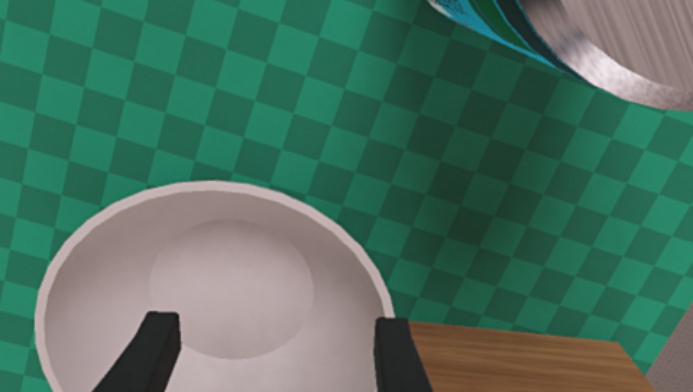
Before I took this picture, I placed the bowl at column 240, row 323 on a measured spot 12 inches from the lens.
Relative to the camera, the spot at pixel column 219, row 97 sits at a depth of 10.2 inches.
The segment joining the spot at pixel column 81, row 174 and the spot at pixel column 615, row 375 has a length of 11.4 inches.
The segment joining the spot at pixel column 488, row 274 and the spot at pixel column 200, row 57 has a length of 7.3 inches.
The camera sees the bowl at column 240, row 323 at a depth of 12 inches.
